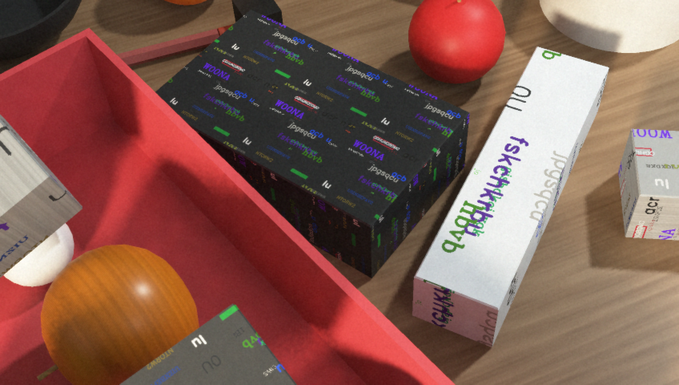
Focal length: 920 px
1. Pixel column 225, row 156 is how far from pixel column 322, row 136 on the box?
5.6 cm.
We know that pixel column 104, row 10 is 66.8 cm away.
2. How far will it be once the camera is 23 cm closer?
43.8 cm.
